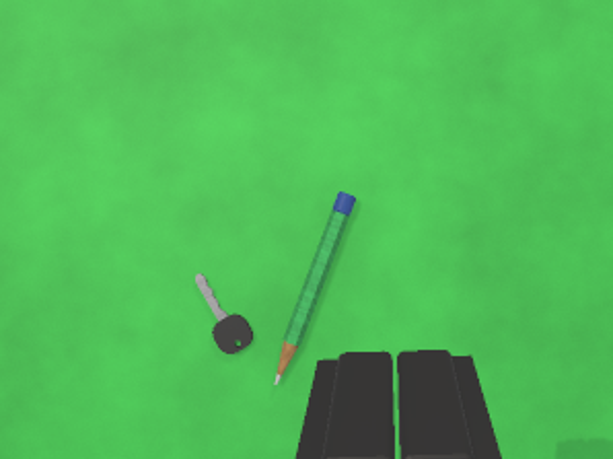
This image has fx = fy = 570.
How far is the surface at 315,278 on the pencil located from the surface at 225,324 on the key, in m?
0.06 metres.
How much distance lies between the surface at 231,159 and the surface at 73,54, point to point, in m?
0.11 metres.
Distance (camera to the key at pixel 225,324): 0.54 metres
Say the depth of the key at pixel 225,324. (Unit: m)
0.54 metres.
